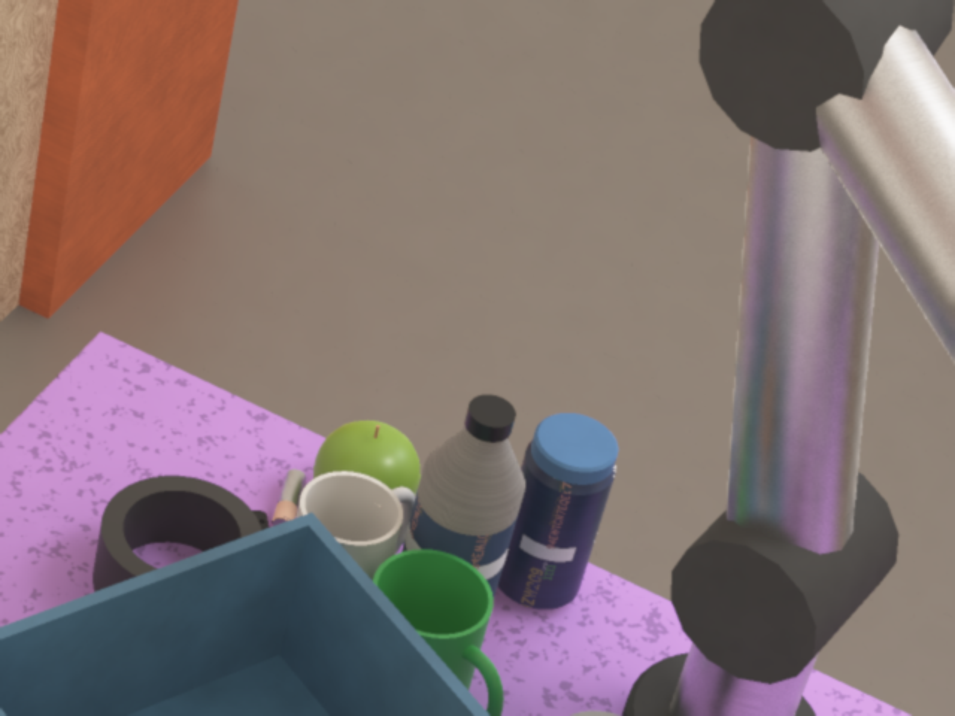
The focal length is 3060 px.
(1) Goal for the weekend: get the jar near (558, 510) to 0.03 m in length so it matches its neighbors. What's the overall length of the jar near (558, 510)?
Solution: approx. 0.14 m
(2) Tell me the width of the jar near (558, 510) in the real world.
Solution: approx. 0.05 m
